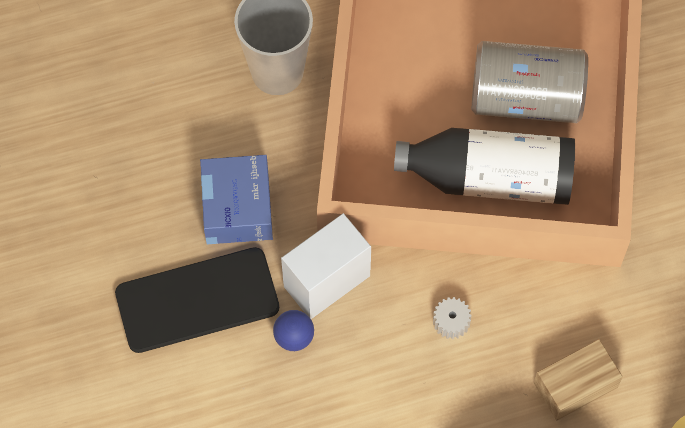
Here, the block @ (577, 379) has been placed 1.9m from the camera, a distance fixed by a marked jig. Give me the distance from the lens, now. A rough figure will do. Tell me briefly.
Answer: The camera is 1.9m from the block @ (577, 379).
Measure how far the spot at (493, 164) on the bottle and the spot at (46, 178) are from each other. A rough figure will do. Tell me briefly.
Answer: It comes to 0.5m.
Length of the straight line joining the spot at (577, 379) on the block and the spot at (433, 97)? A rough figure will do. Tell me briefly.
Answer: It comes to 0.3m.
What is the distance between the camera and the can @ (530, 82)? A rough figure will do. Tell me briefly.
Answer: The camera is 2m from the can @ (530, 82).
